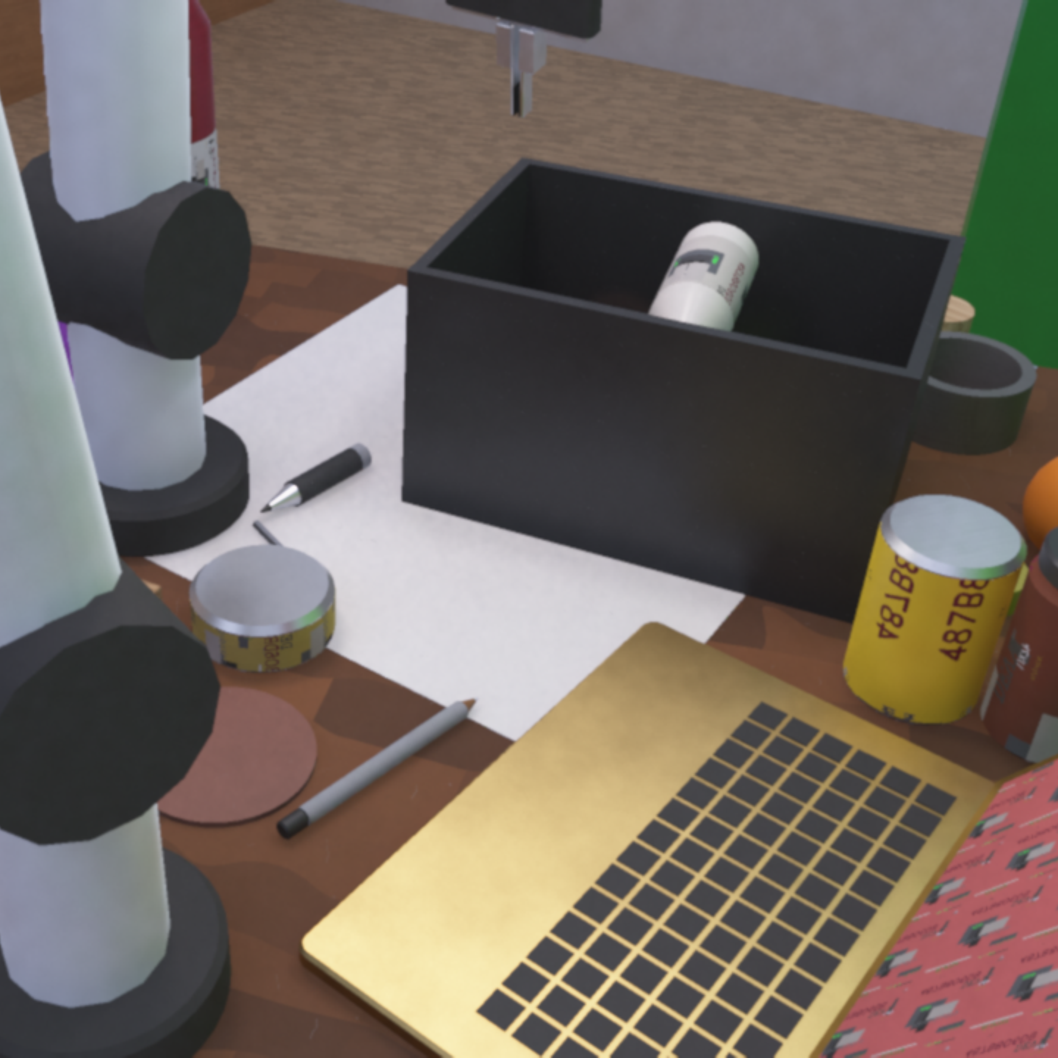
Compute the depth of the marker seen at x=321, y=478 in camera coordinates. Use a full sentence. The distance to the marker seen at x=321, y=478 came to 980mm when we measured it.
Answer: In camera coordinates, the marker seen at x=321, y=478 has a depth of 980mm.
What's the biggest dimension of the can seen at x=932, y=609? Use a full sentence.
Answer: The longest visible dimension of the can seen at x=932, y=609 is 126mm.
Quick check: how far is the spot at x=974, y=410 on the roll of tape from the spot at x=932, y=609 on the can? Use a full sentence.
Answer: The vector from the spot at x=974, y=410 on the roll of tape to the spot at x=932, y=609 on the can has a length of 310mm.
